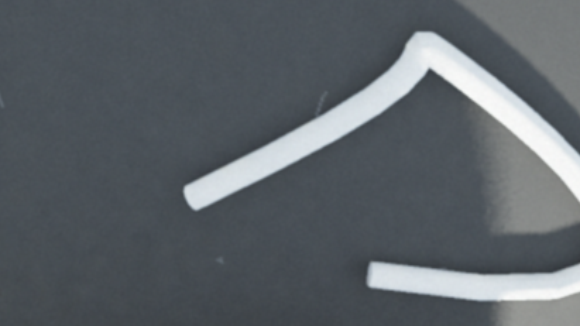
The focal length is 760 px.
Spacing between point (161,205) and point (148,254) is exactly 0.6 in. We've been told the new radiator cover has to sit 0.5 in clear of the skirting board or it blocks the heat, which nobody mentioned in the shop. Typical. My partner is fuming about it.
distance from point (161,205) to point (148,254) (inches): 0.6
